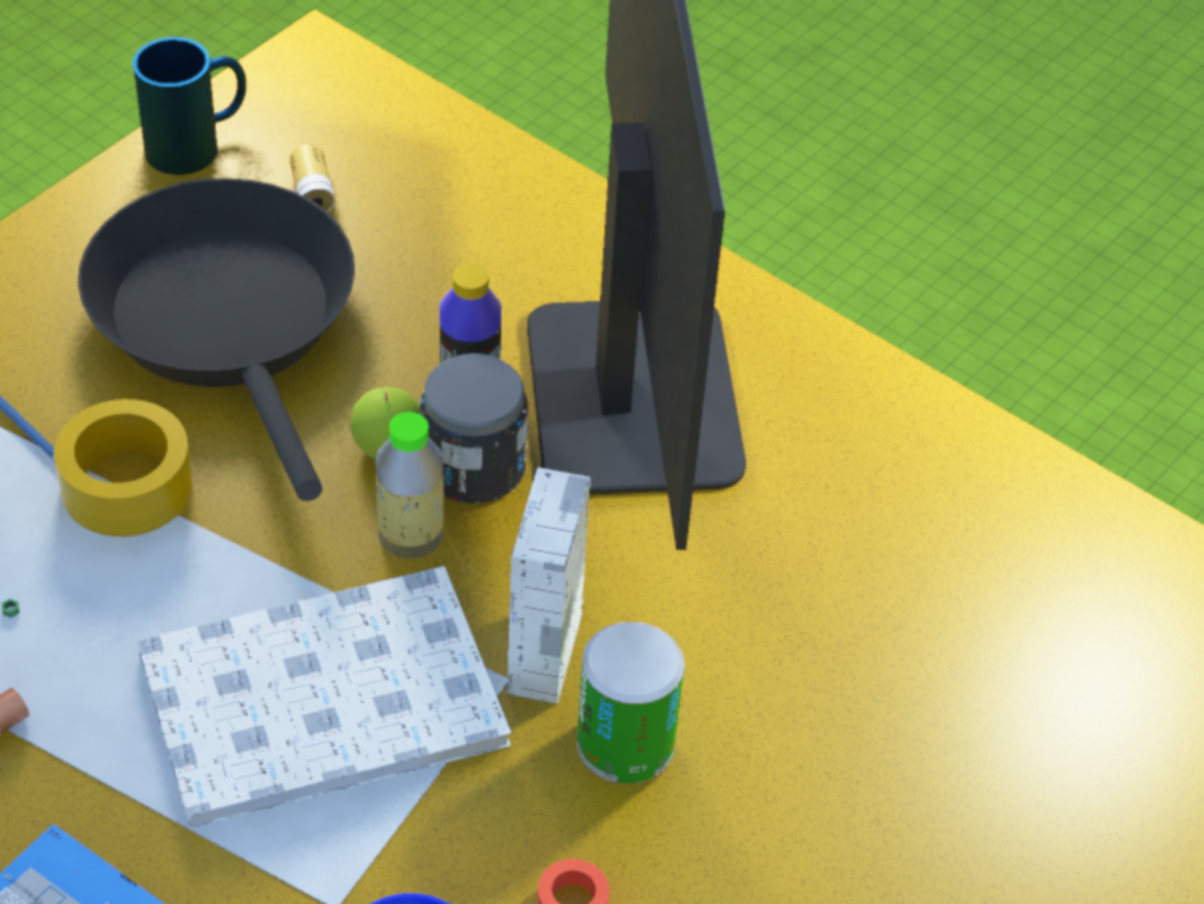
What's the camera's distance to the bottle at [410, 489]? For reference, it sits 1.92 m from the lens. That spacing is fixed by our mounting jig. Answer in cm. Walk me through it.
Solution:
Depth = 192.0 cm (given)
There's nothing to calculate: the depth is 192.0 cm.
